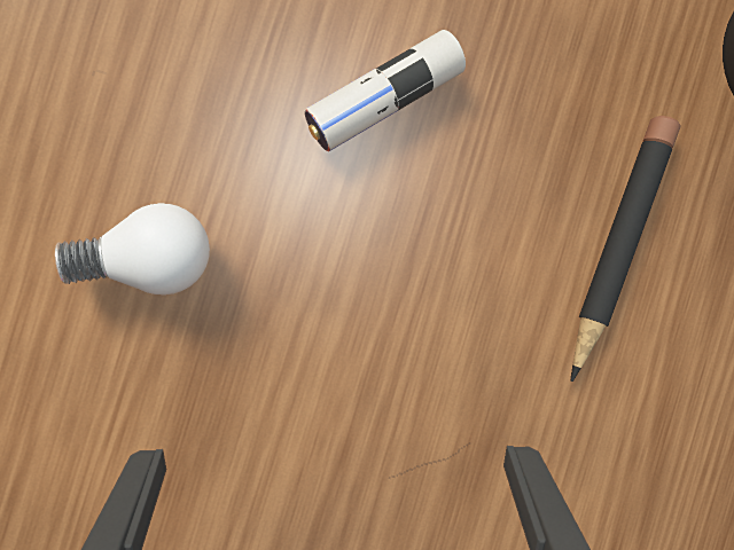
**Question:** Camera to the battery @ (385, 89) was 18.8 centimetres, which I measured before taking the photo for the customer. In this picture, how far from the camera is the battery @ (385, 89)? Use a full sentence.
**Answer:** The range from the camera to the battery @ (385, 89) is 18.8 centimetres.

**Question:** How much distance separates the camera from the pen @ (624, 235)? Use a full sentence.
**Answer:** The distance from the camera to the pen @ (624, 235) is 21.3 centimetres.

